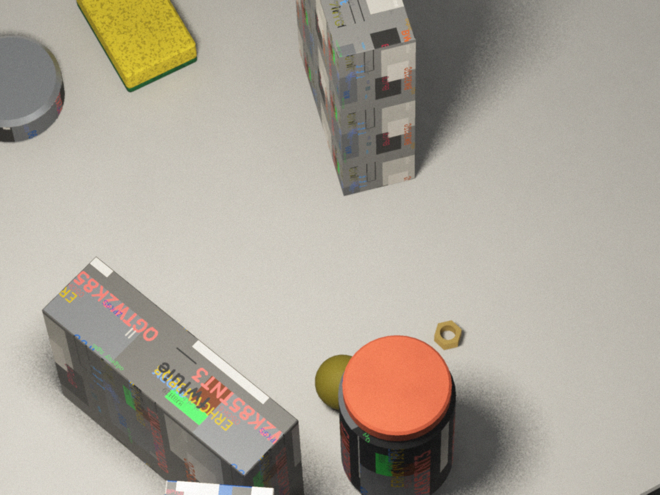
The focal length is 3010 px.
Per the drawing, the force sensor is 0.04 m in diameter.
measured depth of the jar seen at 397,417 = 2.18 m.
